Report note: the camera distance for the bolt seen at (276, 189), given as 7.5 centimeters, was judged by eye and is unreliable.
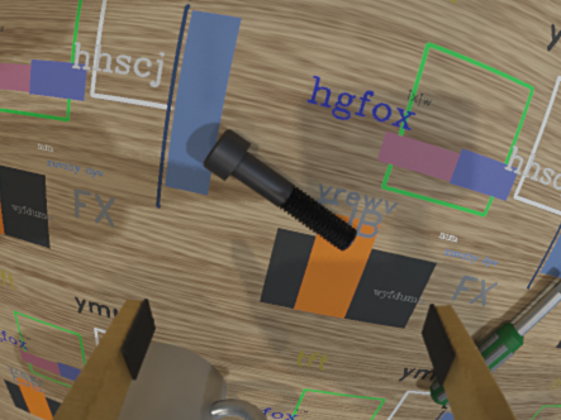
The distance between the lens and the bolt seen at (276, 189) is 15 centimeters.
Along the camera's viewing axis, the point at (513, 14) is 12.7 centimeters out.
